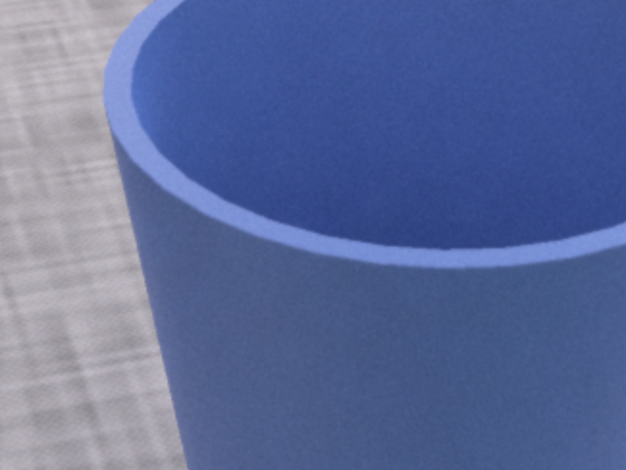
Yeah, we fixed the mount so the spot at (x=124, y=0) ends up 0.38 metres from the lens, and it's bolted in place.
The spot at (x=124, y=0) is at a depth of 0.38 metres.
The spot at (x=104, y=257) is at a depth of 0.31 metres.
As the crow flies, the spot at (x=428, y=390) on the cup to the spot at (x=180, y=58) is 0.05 metres.
